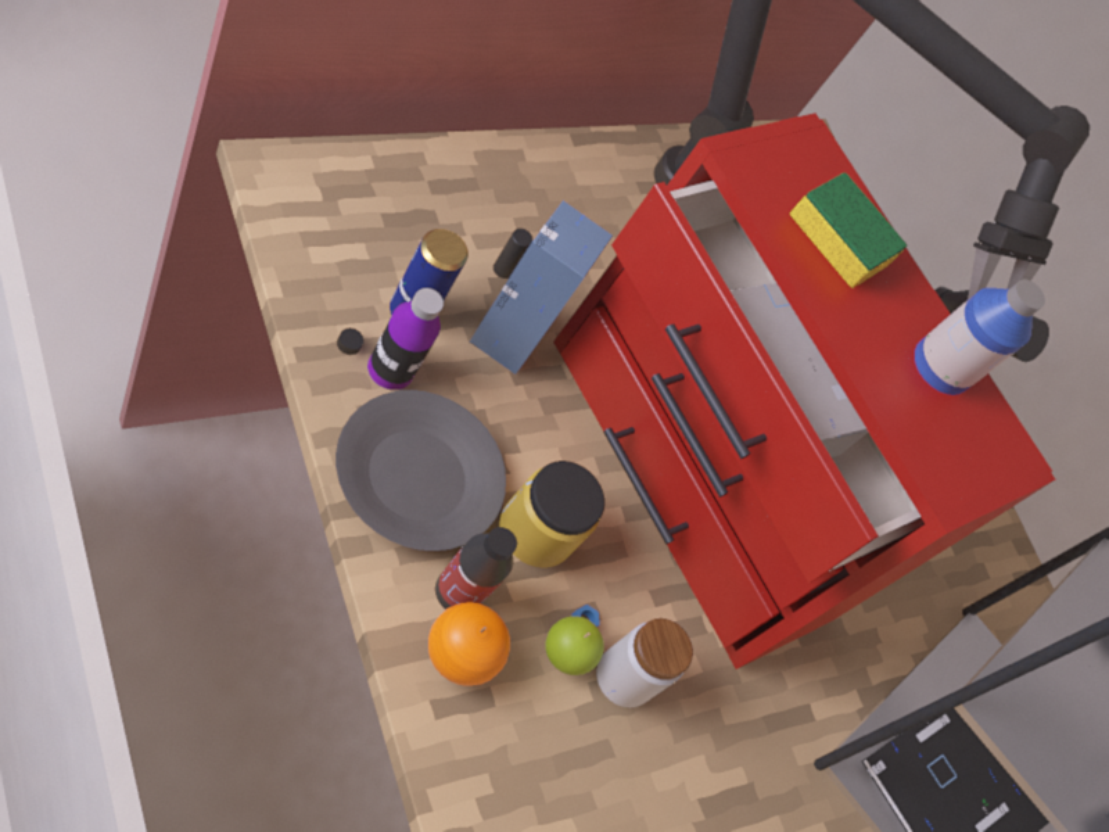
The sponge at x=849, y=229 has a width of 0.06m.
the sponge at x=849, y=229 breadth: 0.06m
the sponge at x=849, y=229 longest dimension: 0.09m
